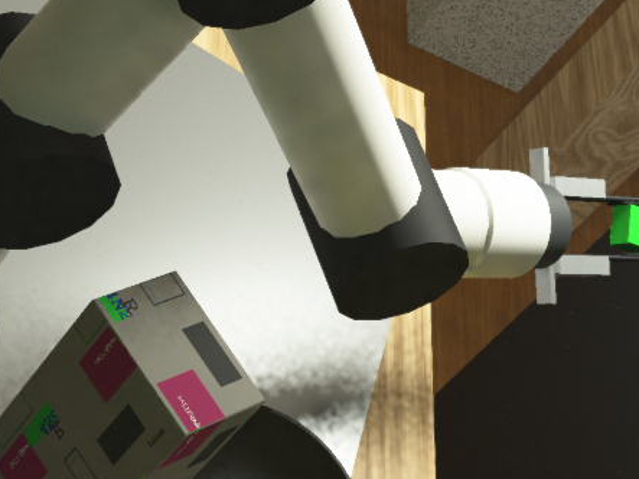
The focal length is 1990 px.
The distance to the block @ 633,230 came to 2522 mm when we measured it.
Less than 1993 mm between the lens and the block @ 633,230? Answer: no
